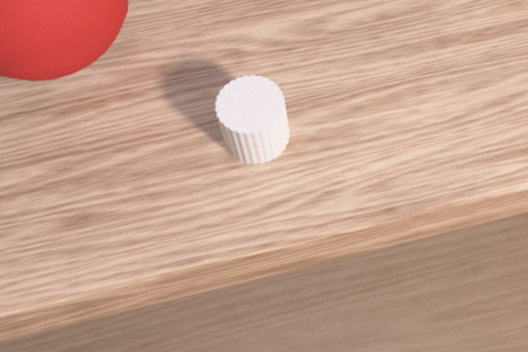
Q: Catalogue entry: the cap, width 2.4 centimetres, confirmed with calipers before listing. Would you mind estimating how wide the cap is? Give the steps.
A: Physical size: about 2.4 cm (given)
There's nothing to calculate: the width is 2.4 cm.
